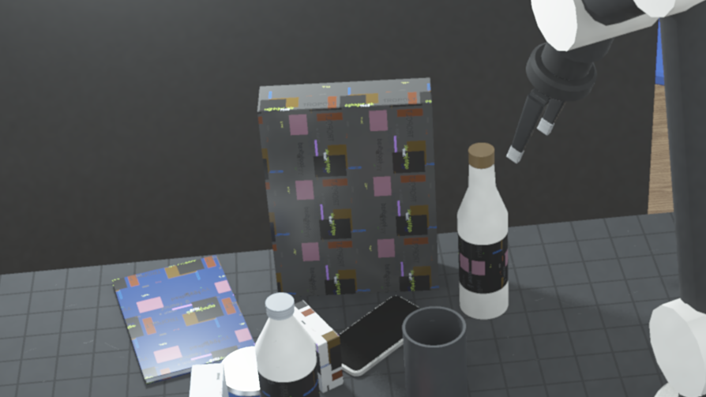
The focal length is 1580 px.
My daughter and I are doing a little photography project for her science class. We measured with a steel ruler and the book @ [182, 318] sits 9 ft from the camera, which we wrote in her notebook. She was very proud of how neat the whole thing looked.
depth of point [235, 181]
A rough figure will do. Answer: About 11 ft
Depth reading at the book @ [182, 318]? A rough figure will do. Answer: 9 ft
